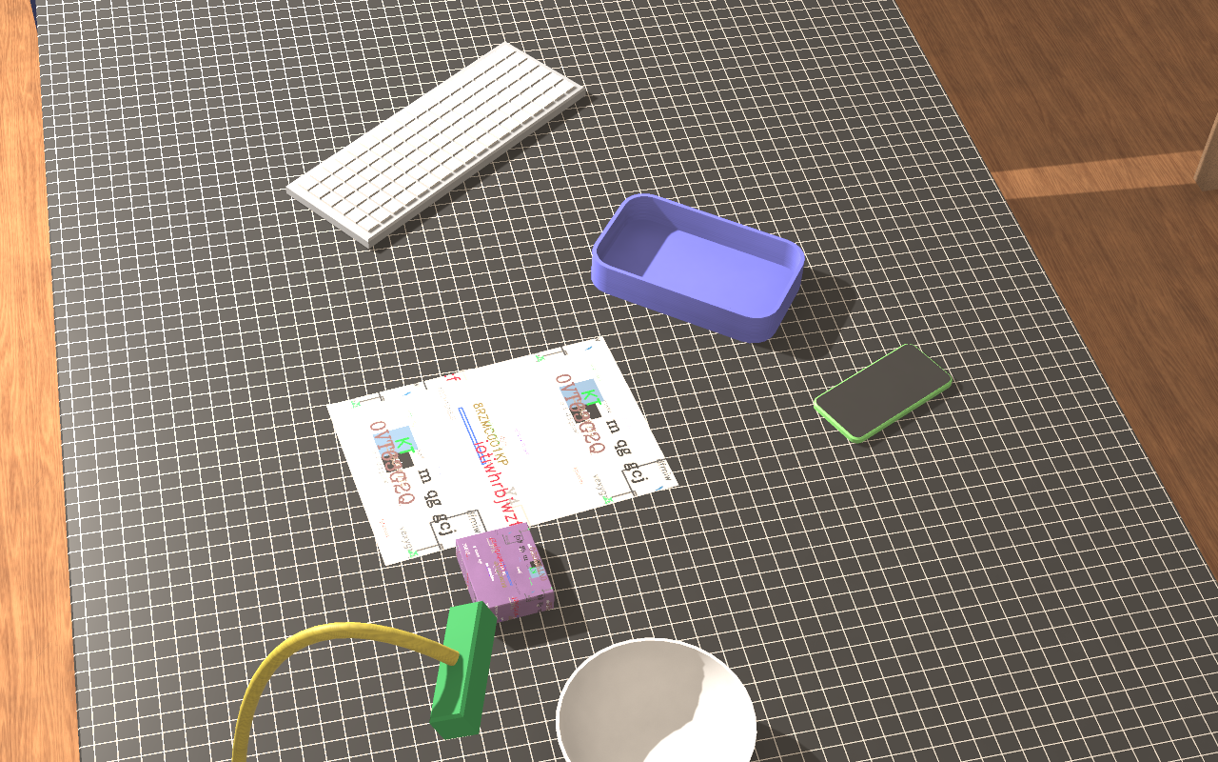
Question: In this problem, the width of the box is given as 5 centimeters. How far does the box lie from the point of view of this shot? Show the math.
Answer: Real span ≈ 5.0 cm, as given
Edge pixels: (467, 586), (542, 561)
Apparent span = √((542 − 467)² + (586 − 561)²) = 79 px
Focal length ≈ 1860 px
Depth = focal length × real span / apparent span = 1860 × 5.0 / 79 = 117.7 cm
